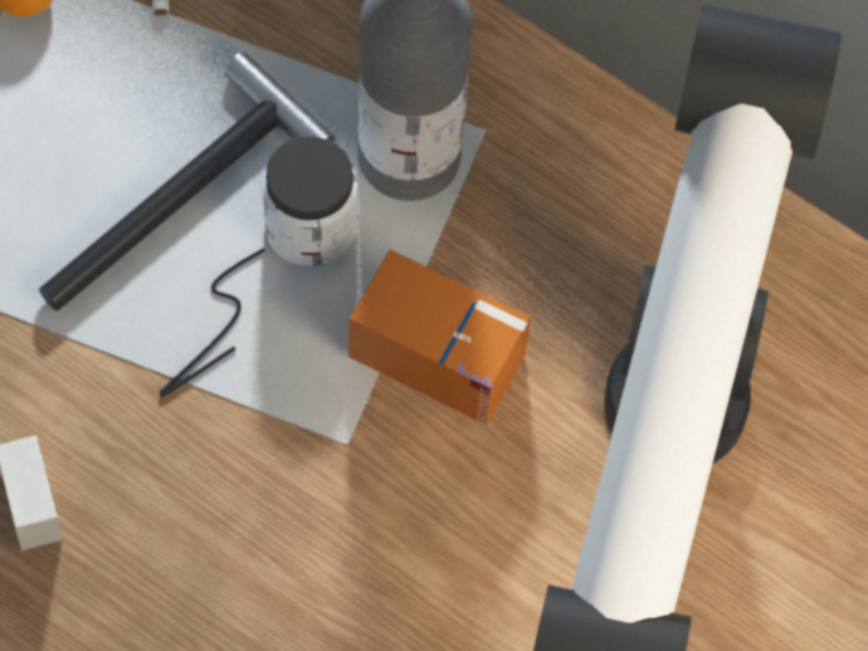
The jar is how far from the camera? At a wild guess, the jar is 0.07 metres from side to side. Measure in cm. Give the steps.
True size ≈ 7.6 cm
Endpoints: (263, 201), (356, 201)
Size in the image = 356 − 263 = 93 px
Focal length ≈ 3140 px
Depth = focal length × true size / size in the image = 3140 × 7.6 / 93 = 256.6 cm
